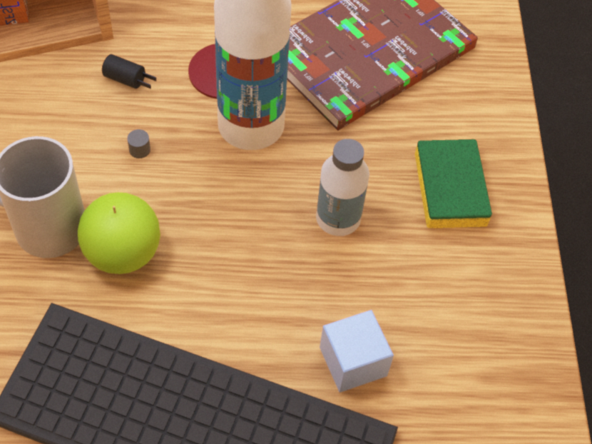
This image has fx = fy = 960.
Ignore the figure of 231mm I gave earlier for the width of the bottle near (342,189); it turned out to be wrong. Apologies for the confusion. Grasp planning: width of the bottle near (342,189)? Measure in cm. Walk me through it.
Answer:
Distance from the camera ≈ 95.8 cm
Edges: (319, 183), (366, 191)
Apparent span = √((366 − 319)² + (191 − 183)²) = 48 px
True span = distance from the camera × apparent span ÷ focal length = 95.8 × 48 ÷ 960 = 4.8 cm
